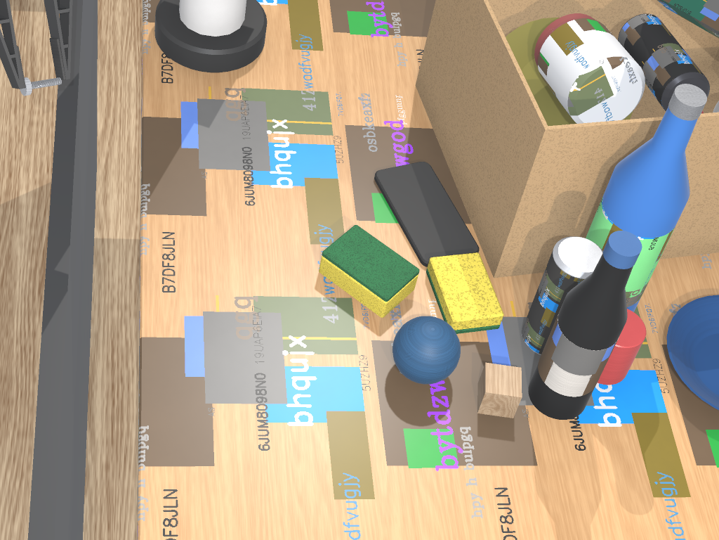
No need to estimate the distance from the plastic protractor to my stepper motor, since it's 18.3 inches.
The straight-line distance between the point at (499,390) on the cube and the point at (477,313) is 4.1 inches.
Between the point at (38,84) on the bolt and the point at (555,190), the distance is 20.7 inches.
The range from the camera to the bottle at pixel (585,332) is 49.3 inches.
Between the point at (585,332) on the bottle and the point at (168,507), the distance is 16 inches.
